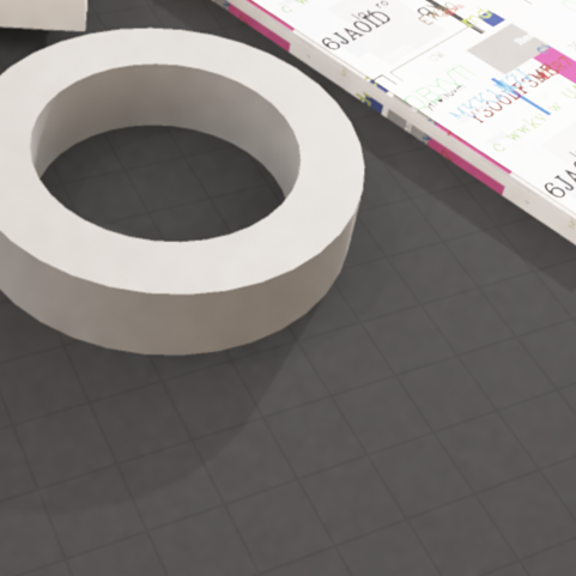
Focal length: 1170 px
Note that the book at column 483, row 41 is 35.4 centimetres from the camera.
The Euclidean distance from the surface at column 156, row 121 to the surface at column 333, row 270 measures 7.3 centimetres.
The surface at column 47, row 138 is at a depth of 29.7 centimetres.
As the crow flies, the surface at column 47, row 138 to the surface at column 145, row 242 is 5.4 centimetres.
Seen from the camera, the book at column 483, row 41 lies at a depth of 35.4 centimetres.
